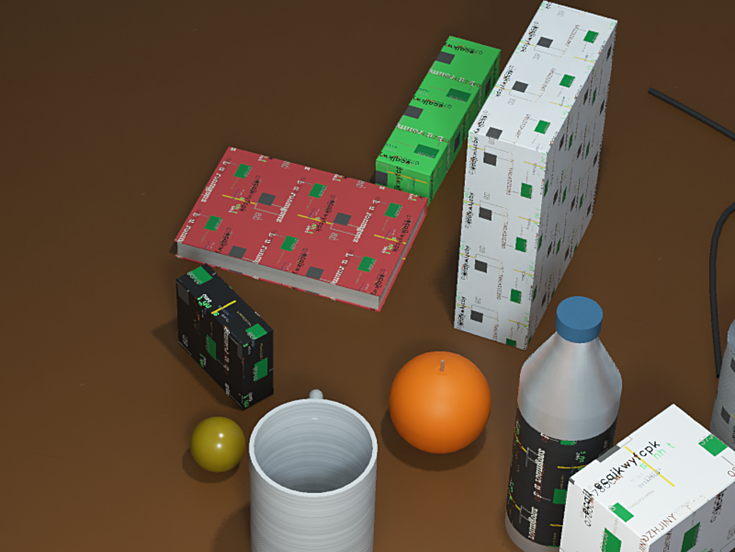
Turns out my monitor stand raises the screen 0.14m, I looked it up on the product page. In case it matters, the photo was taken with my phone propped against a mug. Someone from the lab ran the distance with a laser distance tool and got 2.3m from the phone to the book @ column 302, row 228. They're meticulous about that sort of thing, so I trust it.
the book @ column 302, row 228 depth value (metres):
2.3
